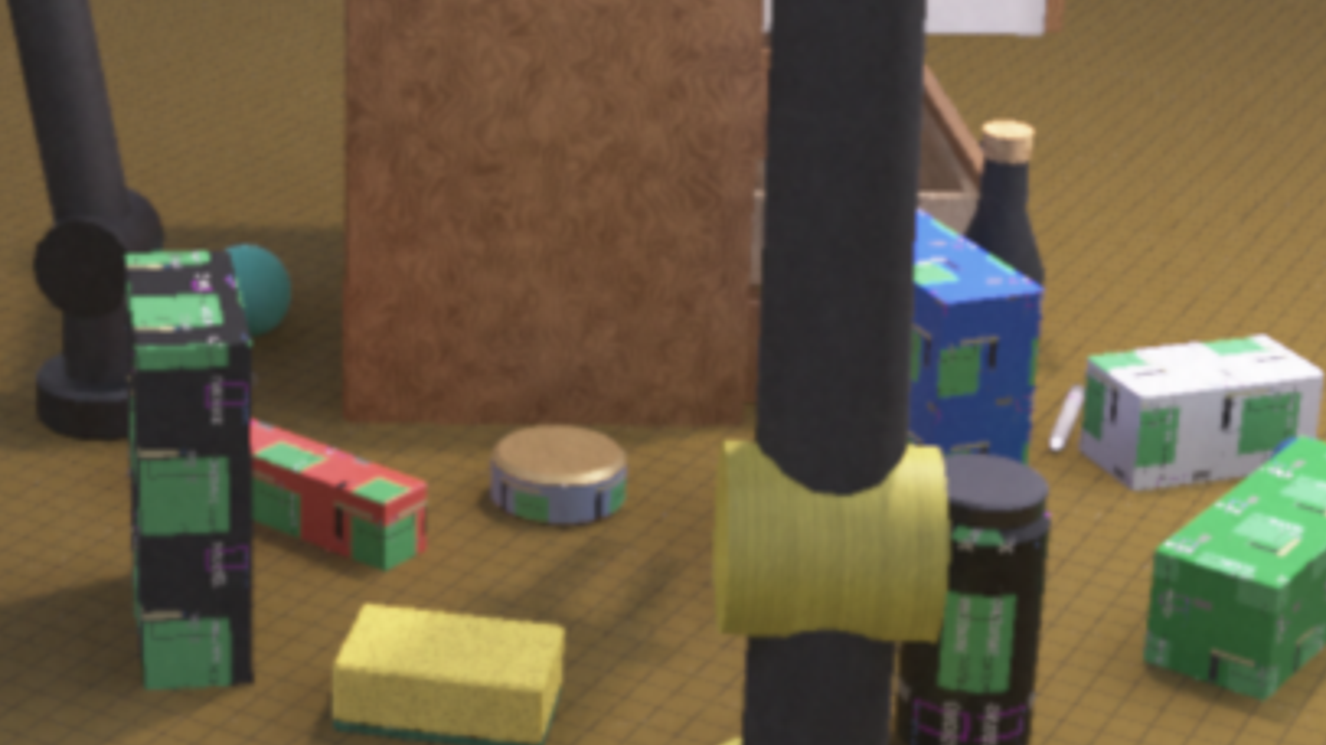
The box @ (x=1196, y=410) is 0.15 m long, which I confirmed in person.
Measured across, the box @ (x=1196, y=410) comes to 0.09 m.
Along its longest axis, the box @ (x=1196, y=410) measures 0.15 m.
